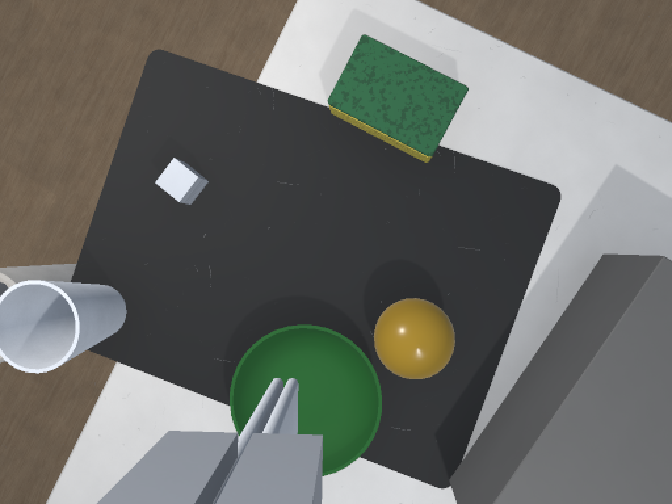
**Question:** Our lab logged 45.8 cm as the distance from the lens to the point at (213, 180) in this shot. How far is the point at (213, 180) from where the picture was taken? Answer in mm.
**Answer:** 458 millimetres

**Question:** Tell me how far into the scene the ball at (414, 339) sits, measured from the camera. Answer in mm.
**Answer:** approx. 380 millimetres

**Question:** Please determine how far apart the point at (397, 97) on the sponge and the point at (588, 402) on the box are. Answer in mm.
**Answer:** approx. 273 millimetres

